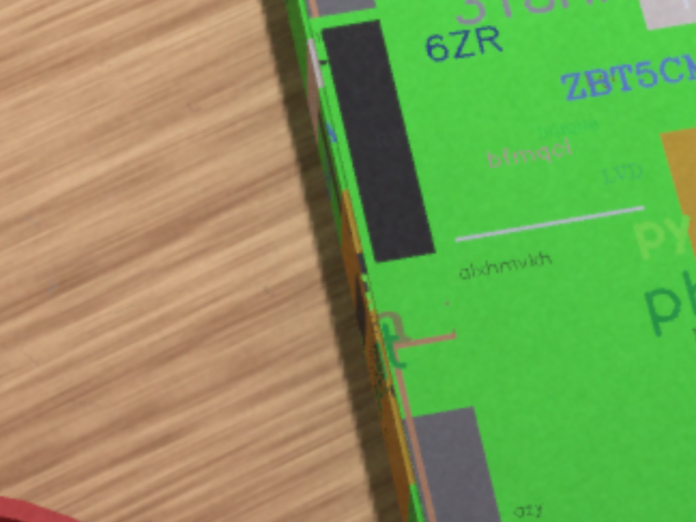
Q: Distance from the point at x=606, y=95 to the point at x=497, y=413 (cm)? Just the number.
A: 6.4
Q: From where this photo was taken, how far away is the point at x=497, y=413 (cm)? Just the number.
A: 56.9
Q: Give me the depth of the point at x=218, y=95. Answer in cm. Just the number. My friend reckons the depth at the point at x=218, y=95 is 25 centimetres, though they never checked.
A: 62.3
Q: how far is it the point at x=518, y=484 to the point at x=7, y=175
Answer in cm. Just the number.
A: 11.4
